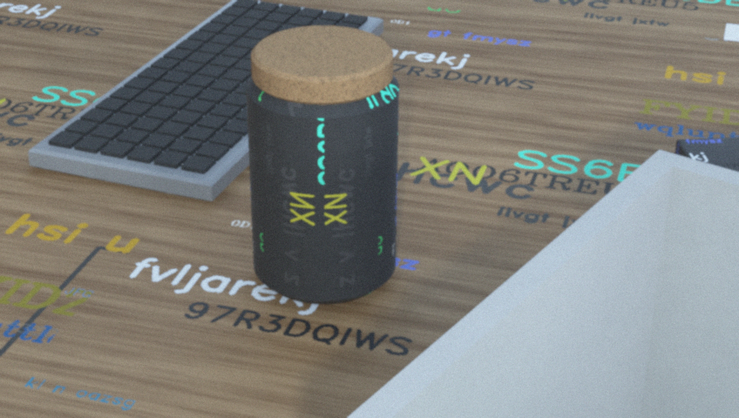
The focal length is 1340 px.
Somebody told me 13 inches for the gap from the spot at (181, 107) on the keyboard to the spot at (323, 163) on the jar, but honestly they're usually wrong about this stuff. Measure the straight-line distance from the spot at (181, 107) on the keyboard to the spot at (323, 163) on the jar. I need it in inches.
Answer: 10.1
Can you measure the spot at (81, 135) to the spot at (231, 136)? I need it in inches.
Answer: 3.8
